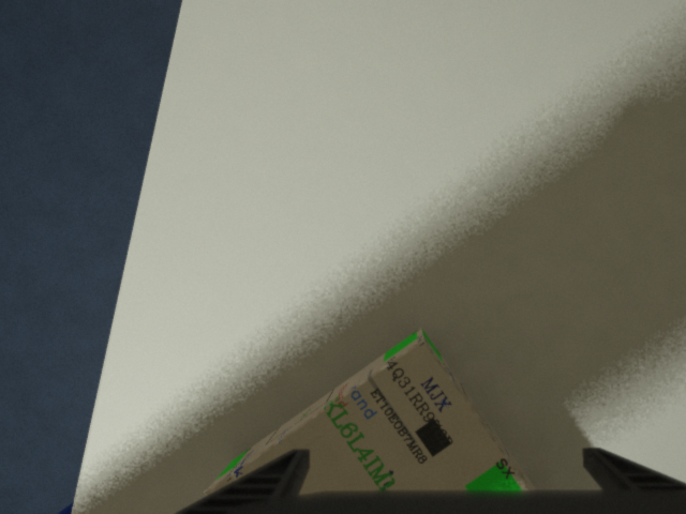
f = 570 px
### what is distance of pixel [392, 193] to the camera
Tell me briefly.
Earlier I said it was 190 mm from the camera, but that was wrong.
266 mm or so.

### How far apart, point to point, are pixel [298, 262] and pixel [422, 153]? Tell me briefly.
That's roughly 77 mm.

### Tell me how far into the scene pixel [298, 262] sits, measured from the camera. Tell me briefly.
271 mm or so.

